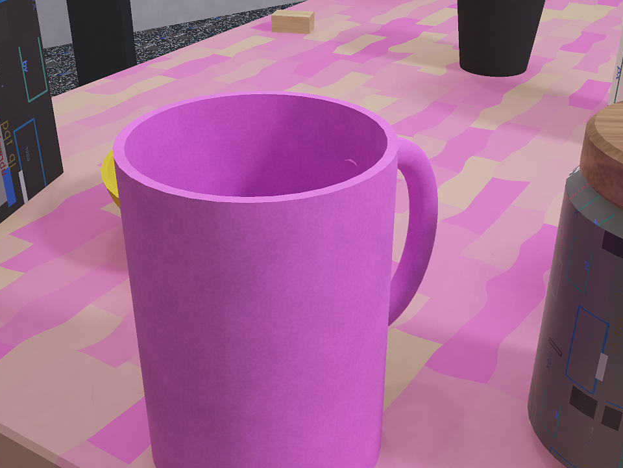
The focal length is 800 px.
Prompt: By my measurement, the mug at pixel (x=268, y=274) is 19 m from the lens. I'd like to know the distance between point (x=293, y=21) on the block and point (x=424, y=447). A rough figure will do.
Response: 51 cm.

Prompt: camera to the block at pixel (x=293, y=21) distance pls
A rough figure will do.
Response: 70 cm.

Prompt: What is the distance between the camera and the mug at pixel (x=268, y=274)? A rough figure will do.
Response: About 19 cm, going by the photo. Is 19 m a typo?

